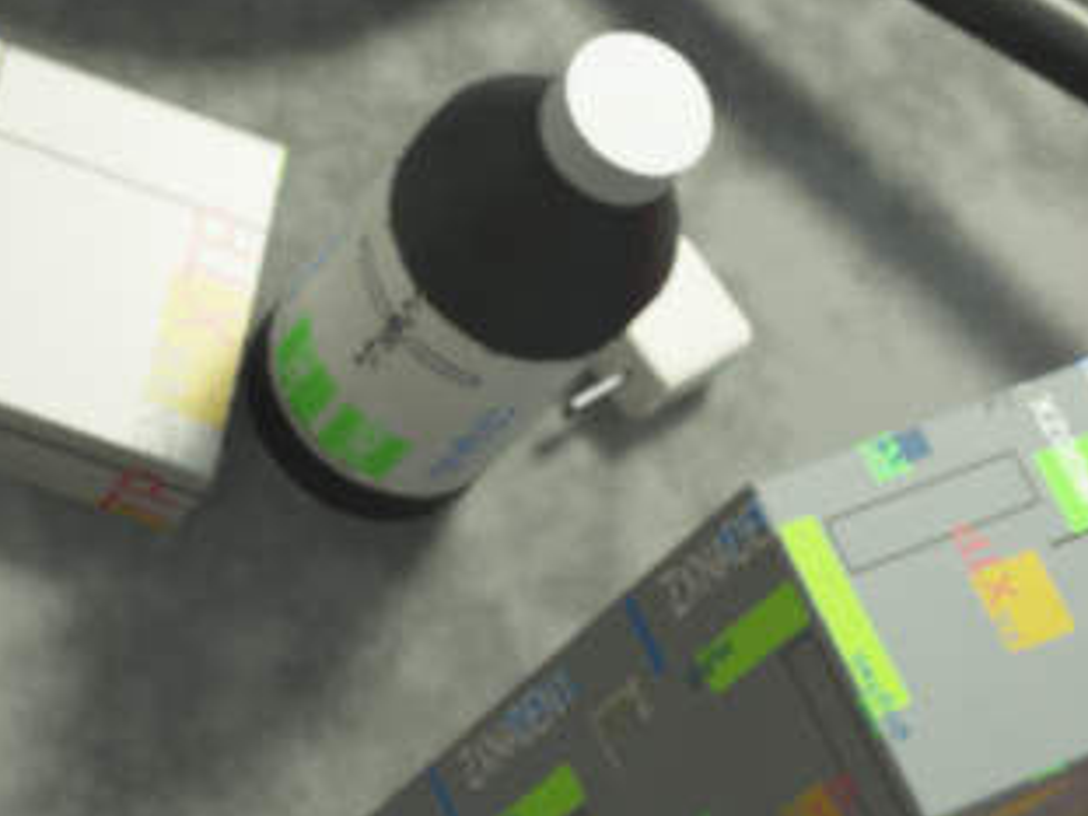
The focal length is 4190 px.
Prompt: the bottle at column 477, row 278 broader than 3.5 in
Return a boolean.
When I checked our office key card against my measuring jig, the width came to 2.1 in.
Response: false

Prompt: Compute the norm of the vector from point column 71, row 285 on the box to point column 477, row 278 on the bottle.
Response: 3.7 in

